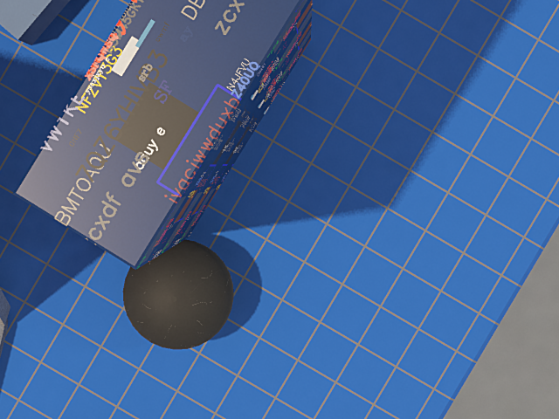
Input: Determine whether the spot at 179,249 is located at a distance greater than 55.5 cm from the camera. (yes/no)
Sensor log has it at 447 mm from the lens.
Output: No
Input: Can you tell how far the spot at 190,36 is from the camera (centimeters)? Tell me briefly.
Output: The camera is 32.3 cm from the spot at 190,36.
